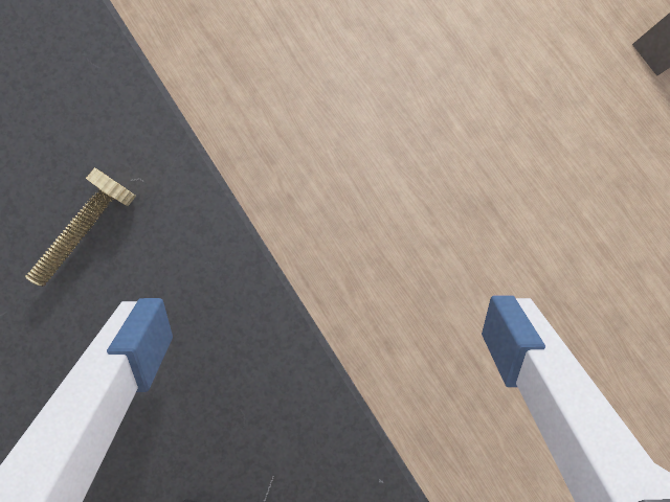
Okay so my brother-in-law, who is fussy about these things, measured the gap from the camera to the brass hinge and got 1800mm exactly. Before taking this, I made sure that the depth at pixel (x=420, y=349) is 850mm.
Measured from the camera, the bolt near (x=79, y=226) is 102mm away.
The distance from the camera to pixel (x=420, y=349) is 850mm.
